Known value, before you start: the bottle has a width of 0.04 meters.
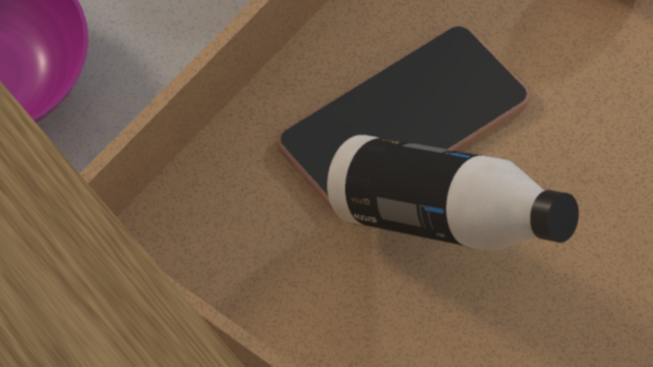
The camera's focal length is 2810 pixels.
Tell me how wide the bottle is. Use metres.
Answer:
0.04 meters.
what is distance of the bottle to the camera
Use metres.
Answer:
~1.24 meters.
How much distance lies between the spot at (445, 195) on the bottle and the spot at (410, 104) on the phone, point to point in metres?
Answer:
~0.11 meters.
